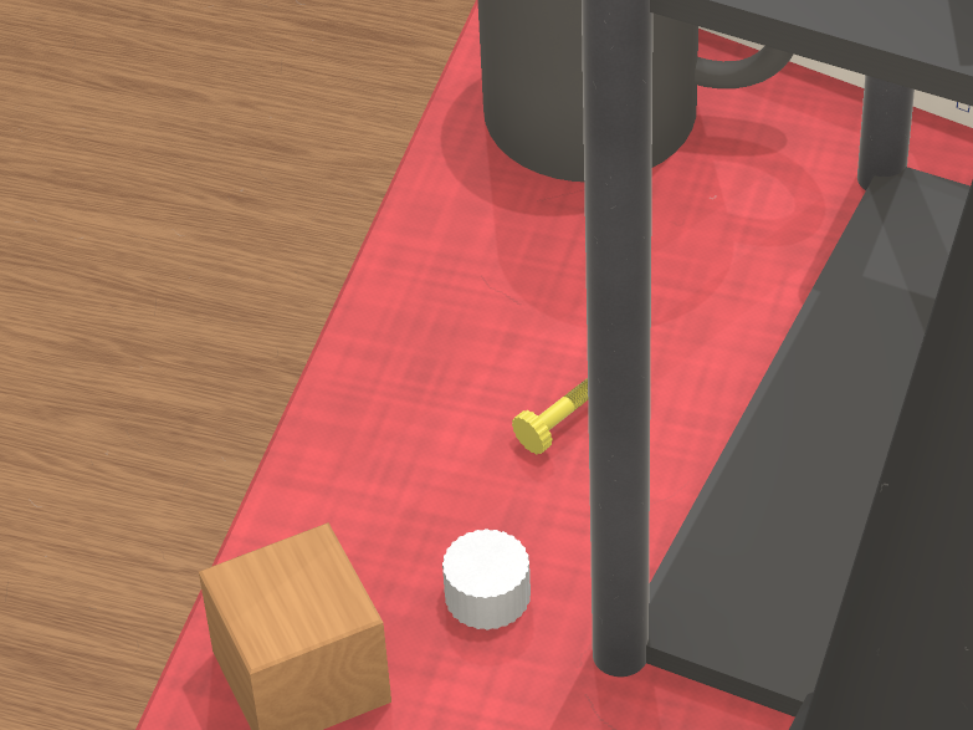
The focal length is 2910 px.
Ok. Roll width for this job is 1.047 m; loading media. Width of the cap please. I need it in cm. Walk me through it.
Distance ≈ 88.5 cm
Endpoints: (443, 582), (530, 575)
Size in the image = √((530 − 443)² + (582 − 575)²) = 87 px
True size = distance × size in the image / focal length = 88.5 × 87 / 2910 = 2.6 cm
